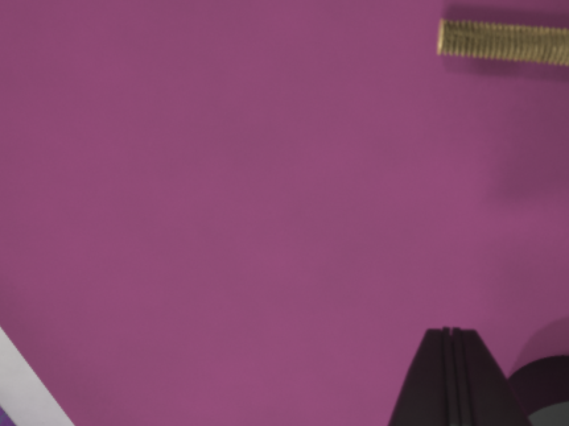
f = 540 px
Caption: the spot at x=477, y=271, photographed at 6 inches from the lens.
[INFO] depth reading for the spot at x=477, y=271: 6 inches.
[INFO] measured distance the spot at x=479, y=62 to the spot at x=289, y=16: 2 inches.
